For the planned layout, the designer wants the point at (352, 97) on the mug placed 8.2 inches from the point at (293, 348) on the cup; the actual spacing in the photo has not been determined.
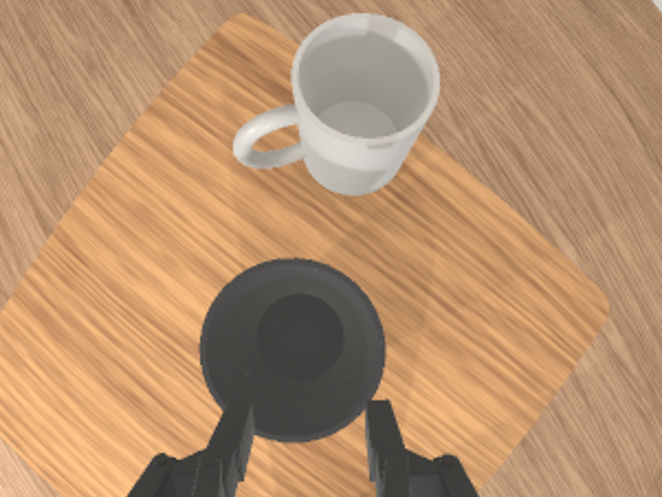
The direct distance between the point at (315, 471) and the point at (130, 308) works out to 6.4 inches.
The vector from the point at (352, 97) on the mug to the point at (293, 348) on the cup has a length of 6.5 inches.
